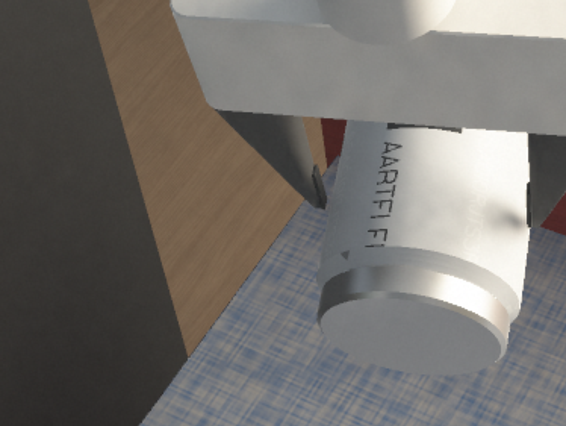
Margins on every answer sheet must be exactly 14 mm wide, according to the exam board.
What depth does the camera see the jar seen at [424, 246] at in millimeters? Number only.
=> 563
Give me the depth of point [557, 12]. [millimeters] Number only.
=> 458
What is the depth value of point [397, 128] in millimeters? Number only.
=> 593
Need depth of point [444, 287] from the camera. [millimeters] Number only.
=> 560
